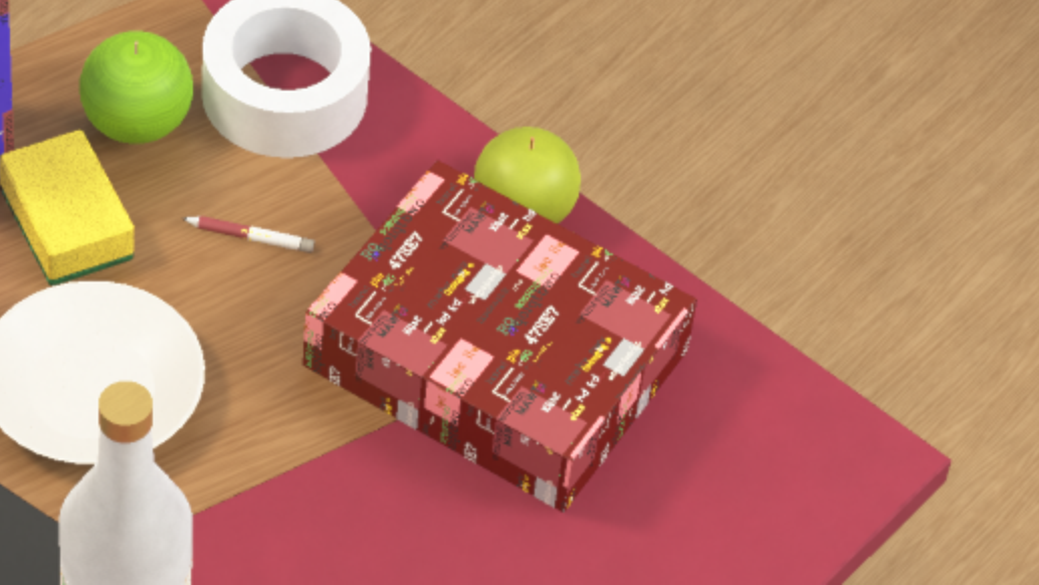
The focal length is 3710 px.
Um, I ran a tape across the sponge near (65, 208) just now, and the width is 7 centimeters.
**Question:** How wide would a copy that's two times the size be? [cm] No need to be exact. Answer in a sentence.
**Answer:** Going by the figure you gave, it's 14 centimeters.

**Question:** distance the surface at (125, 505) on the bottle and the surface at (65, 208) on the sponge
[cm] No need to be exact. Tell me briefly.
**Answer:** 44 centimeters

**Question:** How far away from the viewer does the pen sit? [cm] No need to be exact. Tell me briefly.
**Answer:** Depth: 260 centimeters.

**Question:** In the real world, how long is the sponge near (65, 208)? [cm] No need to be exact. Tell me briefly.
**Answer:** 10 centimeters end to end.

